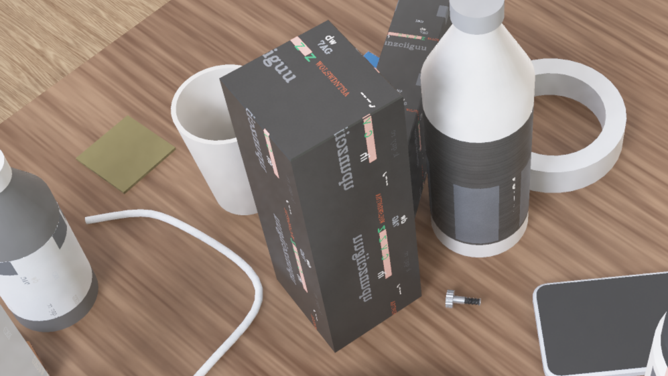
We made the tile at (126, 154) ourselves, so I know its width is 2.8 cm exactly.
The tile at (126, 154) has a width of 2.8 cm.
